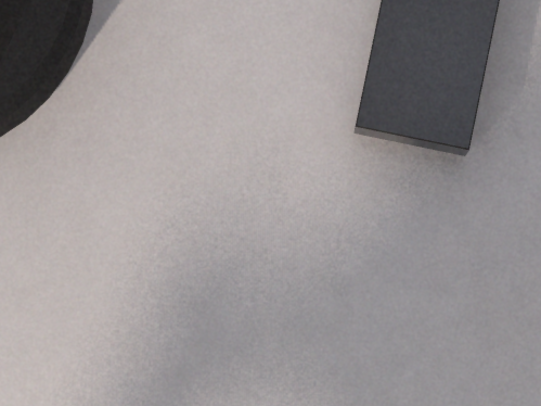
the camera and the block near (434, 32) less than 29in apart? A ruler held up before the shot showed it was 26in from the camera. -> yes
